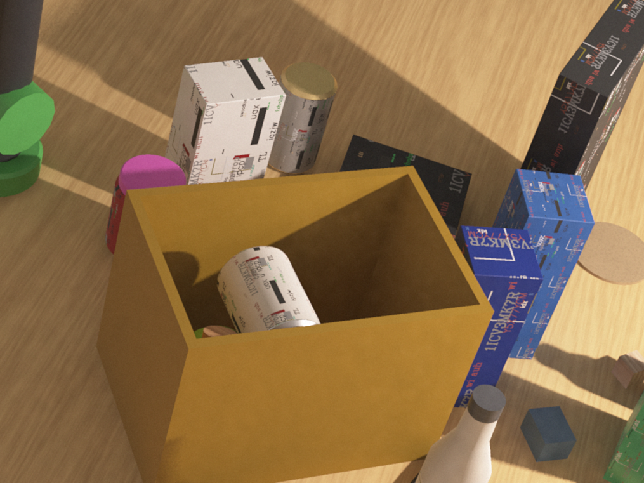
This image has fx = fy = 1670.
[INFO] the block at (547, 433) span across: 5 cm.
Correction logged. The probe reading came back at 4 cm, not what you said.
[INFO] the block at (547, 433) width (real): 4 cm.
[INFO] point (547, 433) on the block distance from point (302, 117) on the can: 40 cm.
